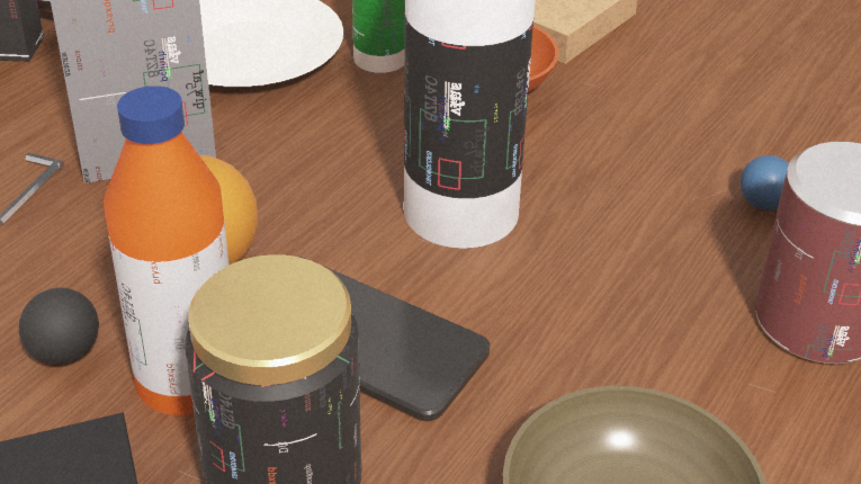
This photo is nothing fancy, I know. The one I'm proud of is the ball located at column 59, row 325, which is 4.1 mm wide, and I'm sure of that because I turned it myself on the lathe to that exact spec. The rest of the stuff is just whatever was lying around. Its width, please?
Roughly 4.1 centimeters. The 4.1 mm figure must have the wrong number or unit.
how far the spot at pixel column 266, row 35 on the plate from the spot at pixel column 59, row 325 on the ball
36.9 centimeters
